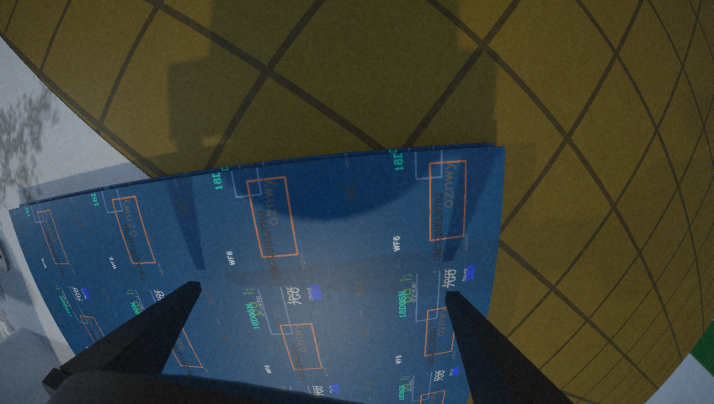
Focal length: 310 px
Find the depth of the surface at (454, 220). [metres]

0.096 meters

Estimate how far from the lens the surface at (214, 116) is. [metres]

0.089 meters

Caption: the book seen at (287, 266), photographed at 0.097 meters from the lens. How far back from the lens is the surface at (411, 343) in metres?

0.112 meters

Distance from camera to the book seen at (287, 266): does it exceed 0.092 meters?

yes

